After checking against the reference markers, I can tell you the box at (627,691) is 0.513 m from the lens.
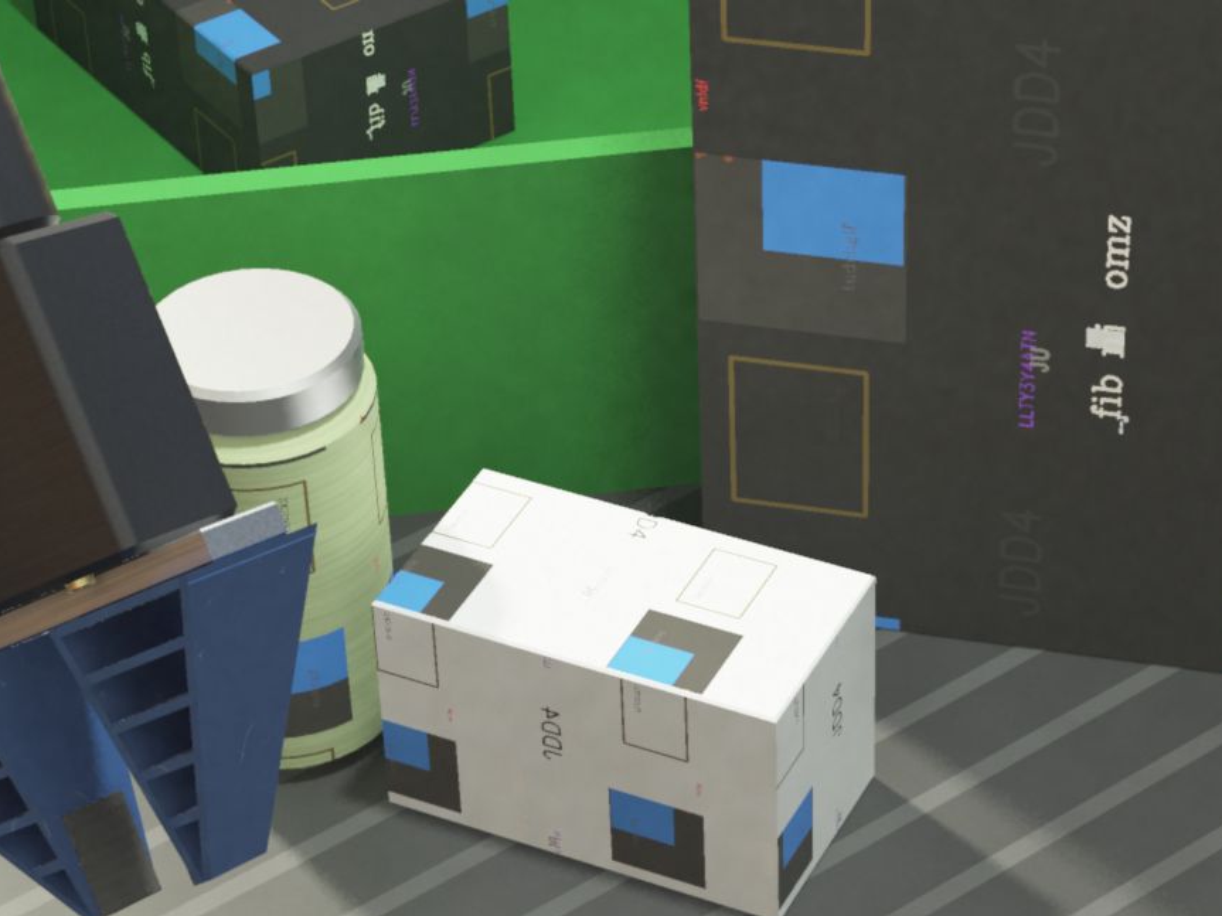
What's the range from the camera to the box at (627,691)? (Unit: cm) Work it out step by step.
Distance ≈ 51.3 cm (as stated)
No estimate is needed, so the answer is 51.3 cm.
